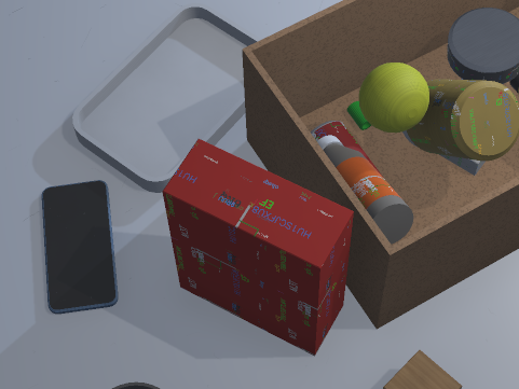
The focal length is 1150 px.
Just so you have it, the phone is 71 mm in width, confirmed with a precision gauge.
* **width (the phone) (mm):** 71
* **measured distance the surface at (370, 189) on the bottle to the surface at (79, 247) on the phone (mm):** 321
